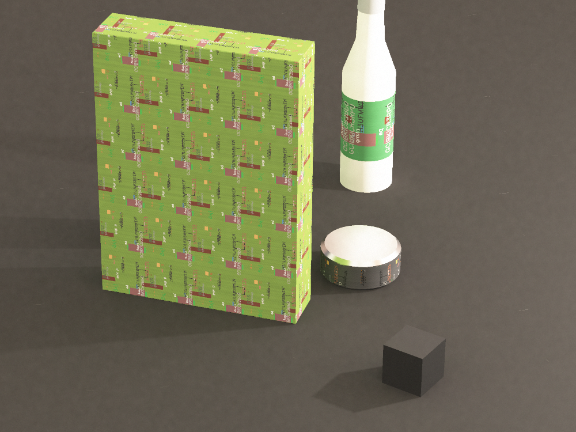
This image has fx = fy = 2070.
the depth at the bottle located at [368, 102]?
around 2.3 metres
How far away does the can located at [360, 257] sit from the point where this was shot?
around 2.16 metres
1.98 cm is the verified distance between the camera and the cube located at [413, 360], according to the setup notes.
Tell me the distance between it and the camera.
I think there's been a mix-up: it looks like 1.98 metres, not 1.98 cm.
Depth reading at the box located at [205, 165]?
around 2.05 metres
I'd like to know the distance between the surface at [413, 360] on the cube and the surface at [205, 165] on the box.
around 0.29 metres
